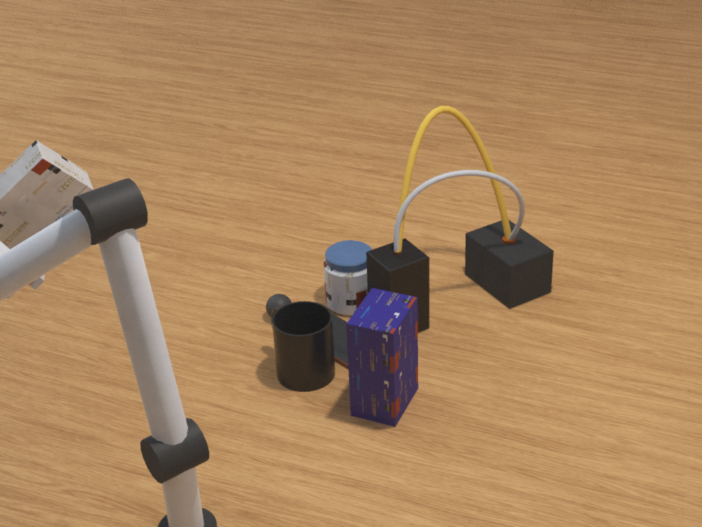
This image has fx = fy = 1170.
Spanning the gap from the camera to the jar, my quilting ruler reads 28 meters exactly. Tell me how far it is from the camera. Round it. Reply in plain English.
That 28 meters doesn't fit this picture. I'd estimate 1.8 meters.
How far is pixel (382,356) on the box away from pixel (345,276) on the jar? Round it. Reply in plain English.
Around 0.3 meters, point to point.
